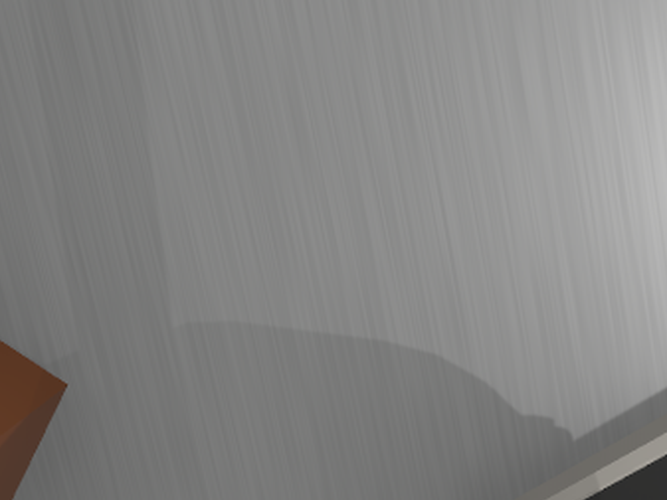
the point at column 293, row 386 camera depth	141 millimeters
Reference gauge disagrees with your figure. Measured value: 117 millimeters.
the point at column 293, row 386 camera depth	117 millimeters
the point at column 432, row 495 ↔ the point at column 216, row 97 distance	61 millimeters
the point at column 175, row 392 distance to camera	123 millimeters
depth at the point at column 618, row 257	99 millimeters
